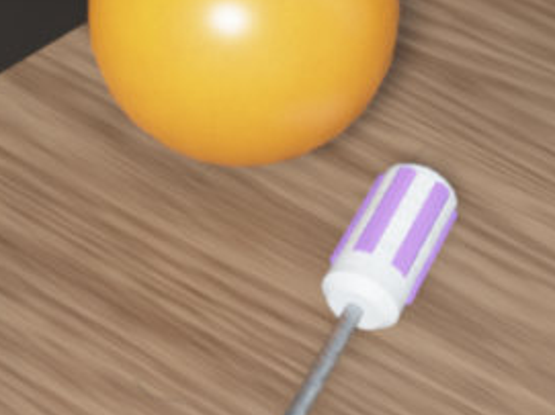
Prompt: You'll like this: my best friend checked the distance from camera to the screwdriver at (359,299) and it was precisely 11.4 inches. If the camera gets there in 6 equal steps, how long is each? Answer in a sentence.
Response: That would be 1.9 inches.

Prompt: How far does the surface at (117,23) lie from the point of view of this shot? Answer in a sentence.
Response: Measured from the camera, the surface at (117,23) is 11.4 inches away.

